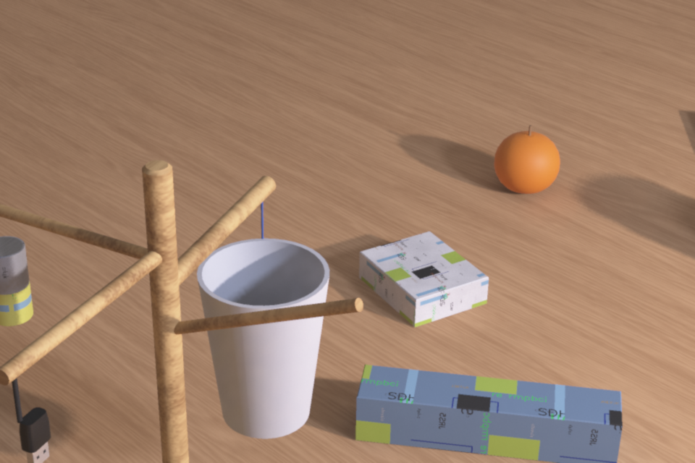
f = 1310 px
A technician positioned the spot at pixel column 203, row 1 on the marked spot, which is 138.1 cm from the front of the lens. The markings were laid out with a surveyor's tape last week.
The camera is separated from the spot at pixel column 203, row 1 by 138.1 cm.
